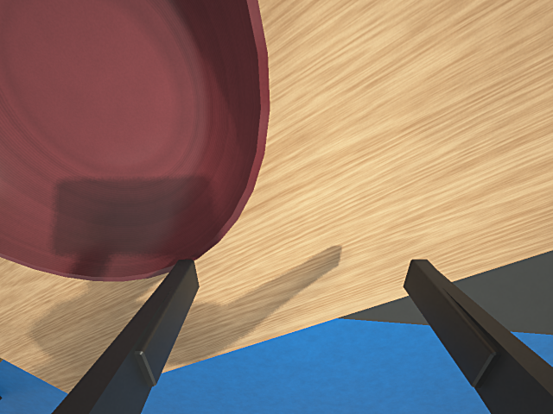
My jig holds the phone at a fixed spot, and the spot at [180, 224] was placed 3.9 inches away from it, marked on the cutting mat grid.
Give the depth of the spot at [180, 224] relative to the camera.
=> 3.9 inches
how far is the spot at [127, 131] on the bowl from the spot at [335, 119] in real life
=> 3.6 inches
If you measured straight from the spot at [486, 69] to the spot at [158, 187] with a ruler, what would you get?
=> 5.7 inches
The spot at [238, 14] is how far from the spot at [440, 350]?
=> 54.9 inches
